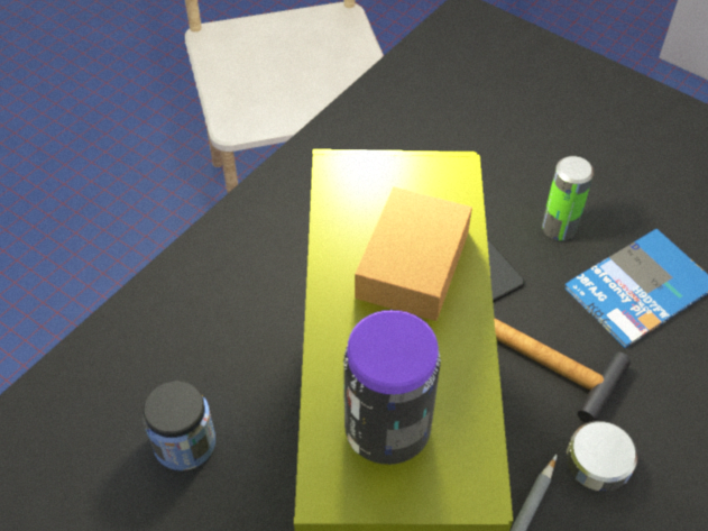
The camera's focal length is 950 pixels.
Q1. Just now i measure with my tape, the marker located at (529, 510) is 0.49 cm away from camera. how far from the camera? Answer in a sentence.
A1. Roughly 114.5 cm. The 0.49 cm figure must have the wrong number or unit.

